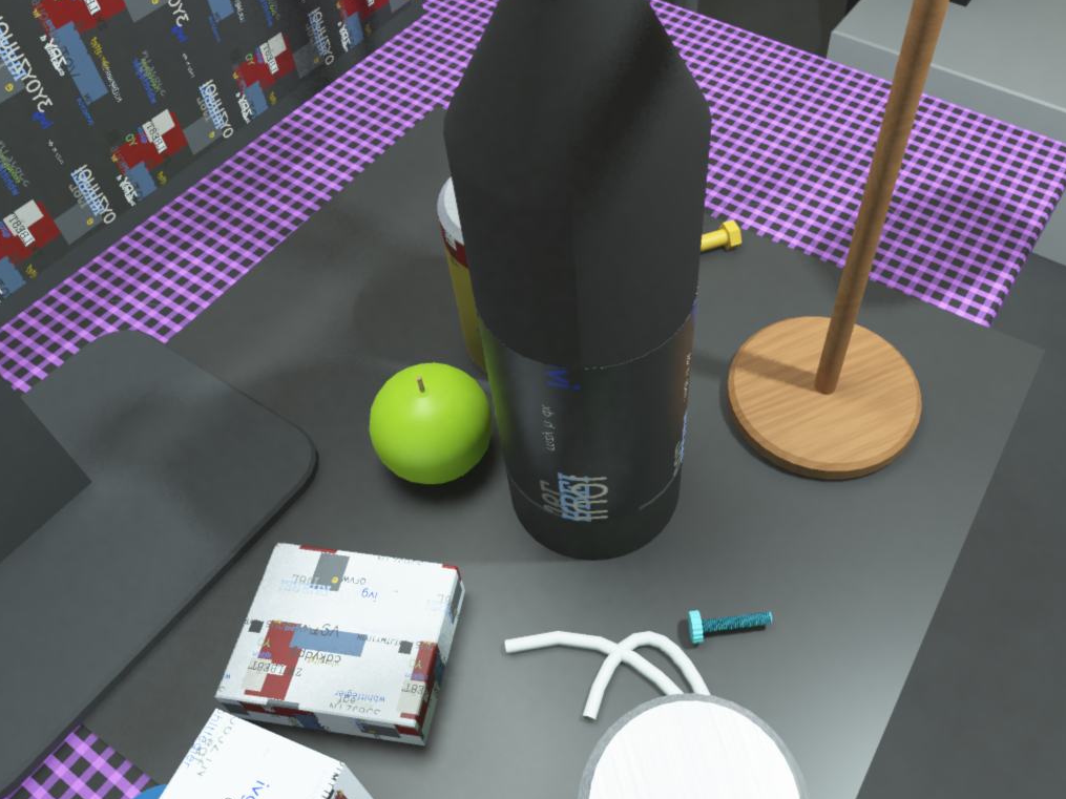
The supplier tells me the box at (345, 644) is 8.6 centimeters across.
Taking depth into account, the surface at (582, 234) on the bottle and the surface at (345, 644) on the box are 21.9 centimeters apart.
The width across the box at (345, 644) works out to 8.6 centimeters.
